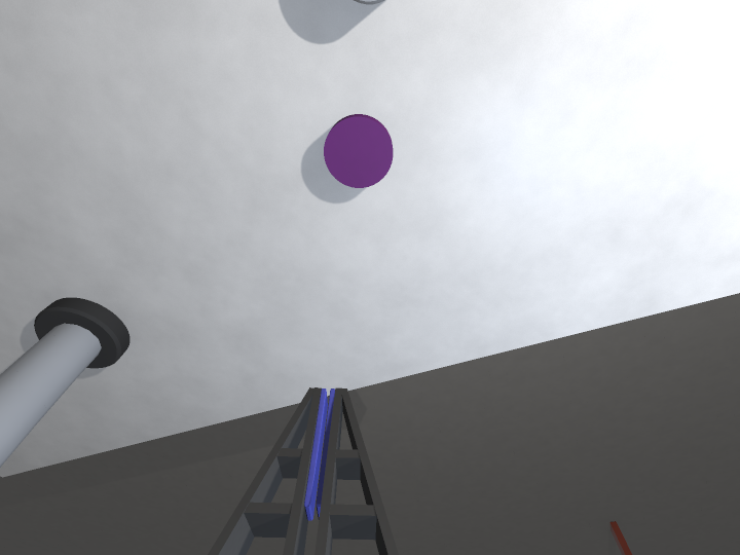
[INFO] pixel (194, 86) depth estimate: 27.8 cm
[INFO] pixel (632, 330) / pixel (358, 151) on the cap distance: 172.6 cm
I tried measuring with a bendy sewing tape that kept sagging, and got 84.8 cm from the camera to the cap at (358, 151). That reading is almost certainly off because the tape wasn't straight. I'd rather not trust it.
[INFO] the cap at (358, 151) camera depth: 28.8 cm
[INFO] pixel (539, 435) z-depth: 195.4 cm
